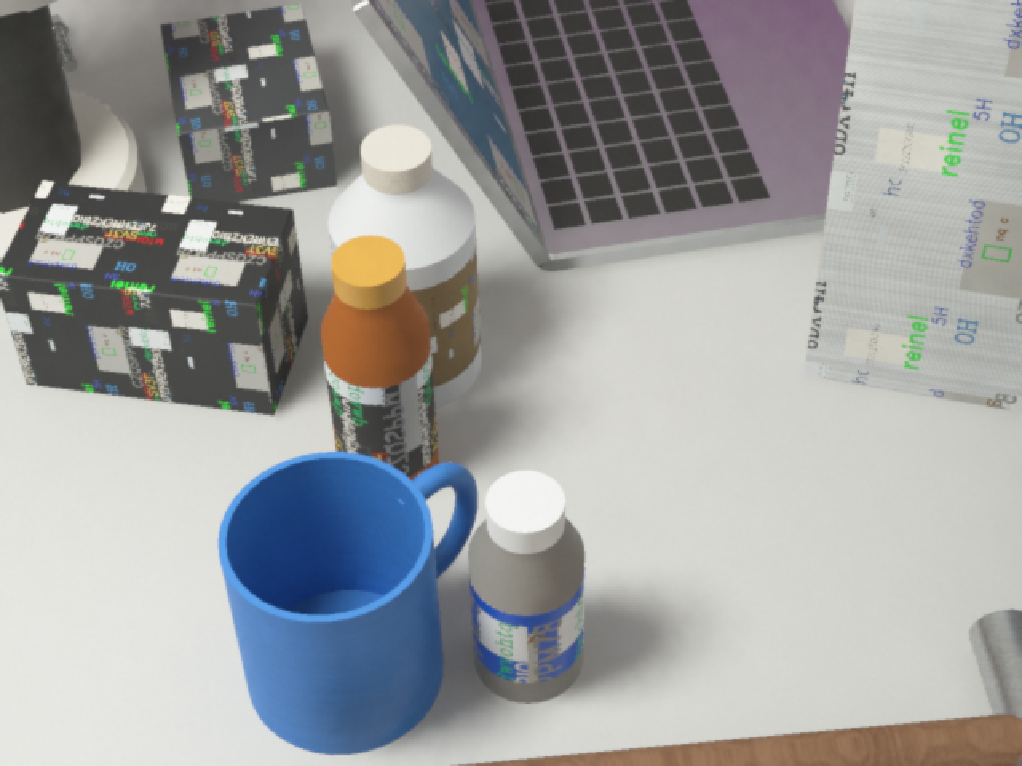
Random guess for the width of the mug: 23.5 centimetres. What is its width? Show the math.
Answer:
Distance ≈ 74.3 cm
Endpoints: (227, 592), (438, 613)
Size in pixels = √((438 - 227)² + (613 - 592)²) = 212 px
Focal length ≈ 1940 px
Actual size = distance · size in pixels / focal length = 74.3 · 212 / 1940 = 8.1 cm
